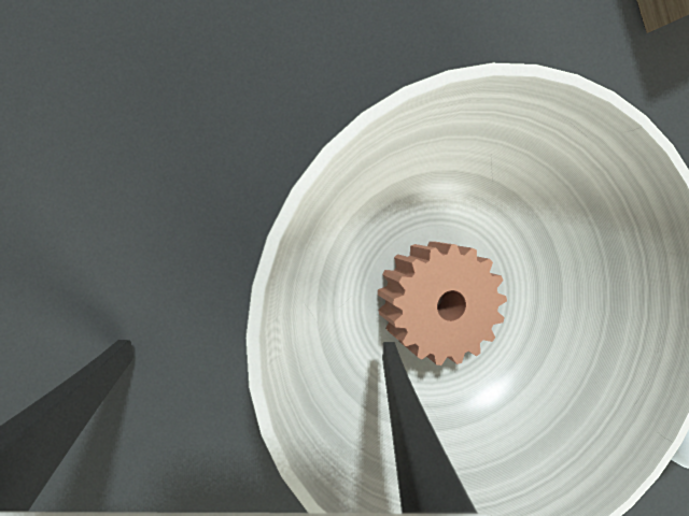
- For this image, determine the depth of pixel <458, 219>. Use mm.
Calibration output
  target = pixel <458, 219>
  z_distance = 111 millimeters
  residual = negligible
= 111
